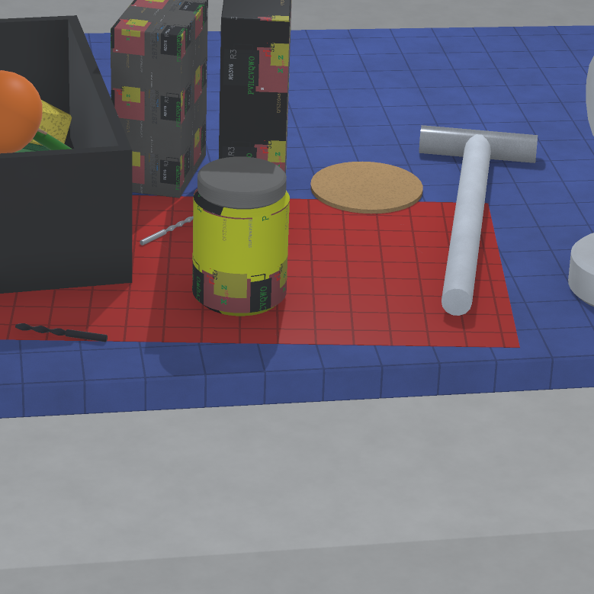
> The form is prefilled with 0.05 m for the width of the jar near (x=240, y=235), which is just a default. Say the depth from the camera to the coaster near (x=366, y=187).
about 1.97 m
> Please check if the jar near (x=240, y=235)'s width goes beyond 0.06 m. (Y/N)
Y
